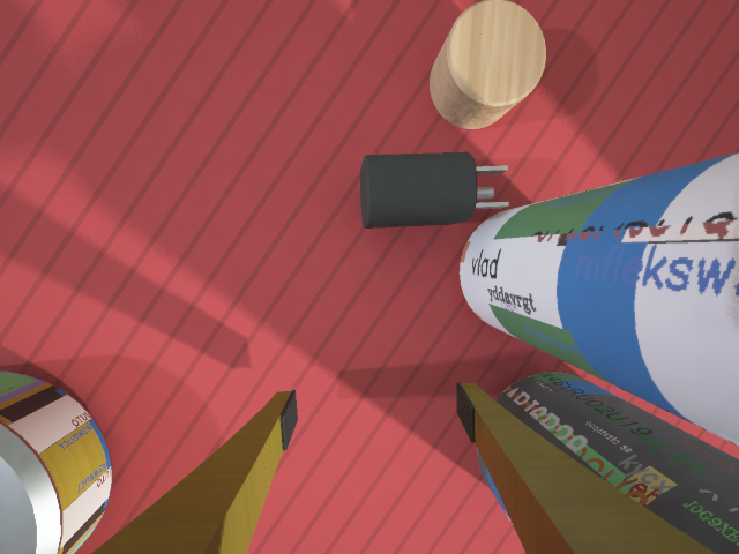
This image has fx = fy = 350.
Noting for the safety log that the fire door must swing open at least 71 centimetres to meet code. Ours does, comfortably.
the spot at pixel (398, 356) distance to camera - 15 centimetres.
